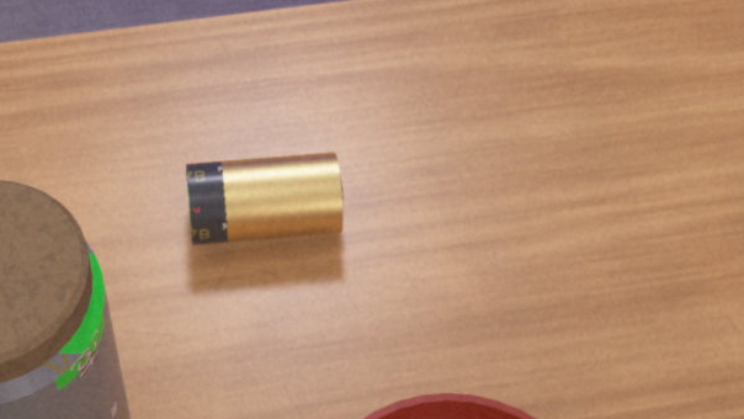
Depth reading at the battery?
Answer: 547 mm
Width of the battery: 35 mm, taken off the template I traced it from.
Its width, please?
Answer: 35 mm
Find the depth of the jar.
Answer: 438 mm
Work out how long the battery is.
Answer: 67 mm
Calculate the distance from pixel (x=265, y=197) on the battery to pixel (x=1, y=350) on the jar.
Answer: 186 mm
